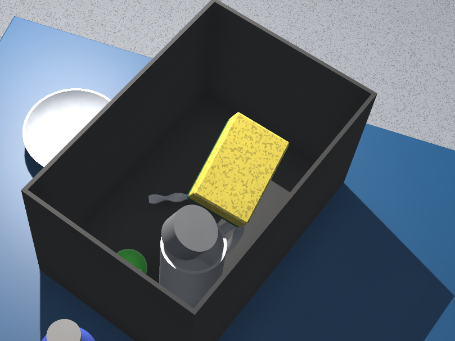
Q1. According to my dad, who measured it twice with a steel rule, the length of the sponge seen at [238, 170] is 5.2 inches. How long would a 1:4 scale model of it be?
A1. 1.3 inches

